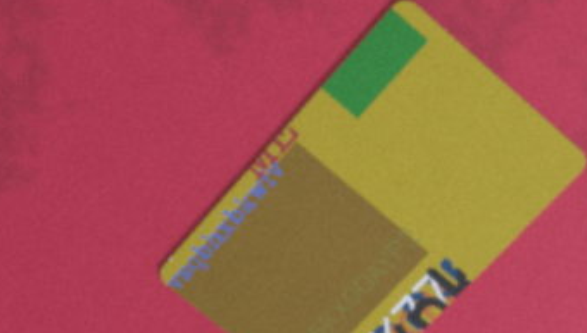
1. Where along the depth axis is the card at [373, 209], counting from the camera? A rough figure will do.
That's 20 centimeters.
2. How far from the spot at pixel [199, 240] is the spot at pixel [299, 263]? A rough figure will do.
About 2 centimeters.
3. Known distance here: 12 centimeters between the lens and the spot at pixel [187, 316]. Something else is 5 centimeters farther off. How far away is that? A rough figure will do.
That comes to 17 centimeters.
